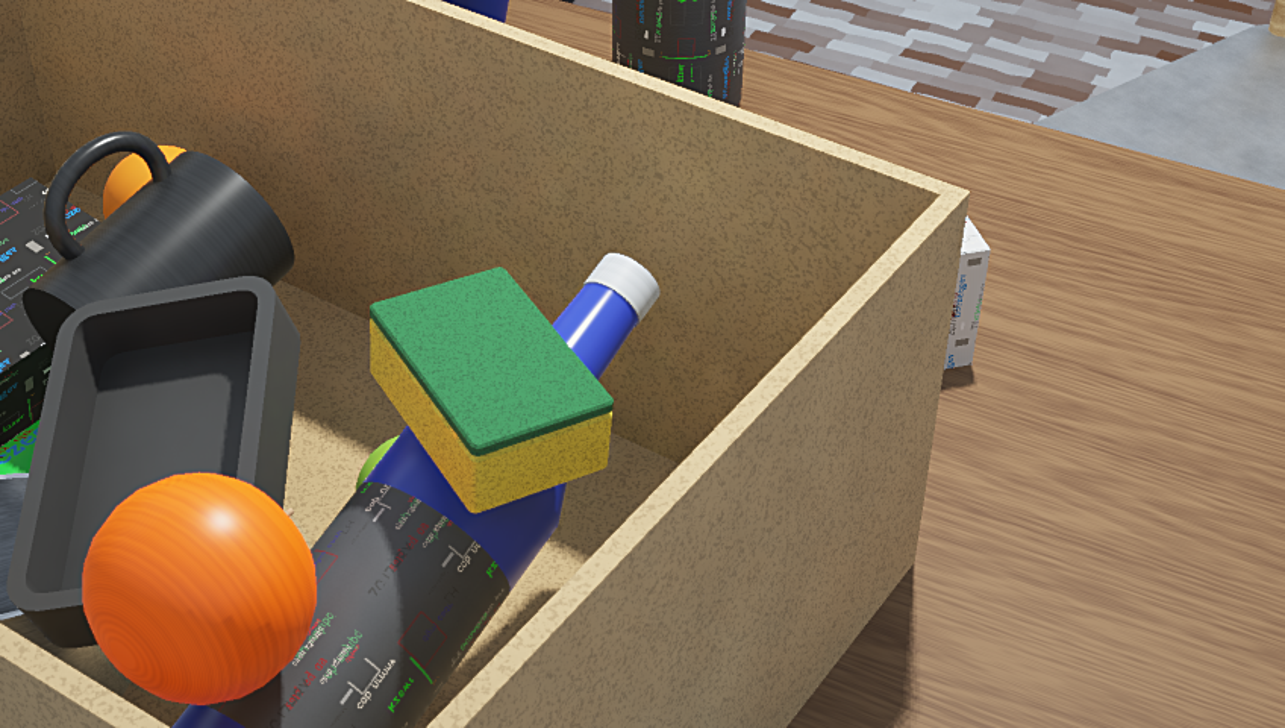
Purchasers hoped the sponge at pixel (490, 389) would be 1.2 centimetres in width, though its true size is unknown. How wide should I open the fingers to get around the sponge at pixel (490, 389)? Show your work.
Depth ≈ 74.1 cm
Edges: (417, 436), (559, 335)
Span in pixels = √((559 − 417)² + (436 − 335)²) = 174 px
Focal length ≈ 1880 px
Physical span = depth × span in pixels ÷ focal length = 74.1 × 174 ÷ 1880 = 6.9 cm
